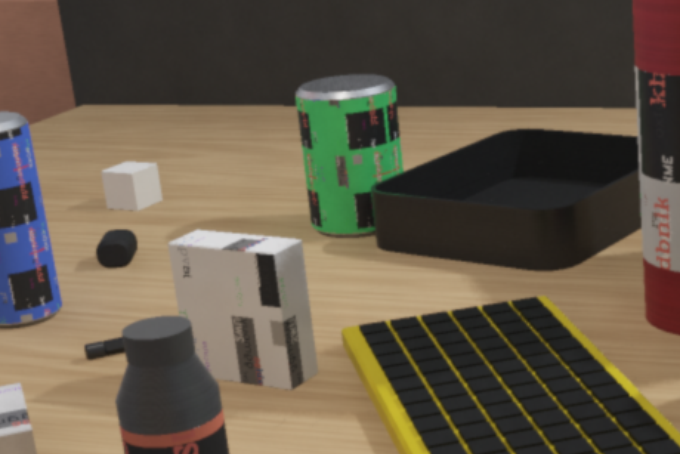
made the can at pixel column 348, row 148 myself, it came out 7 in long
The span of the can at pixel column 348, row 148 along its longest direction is 7 in.
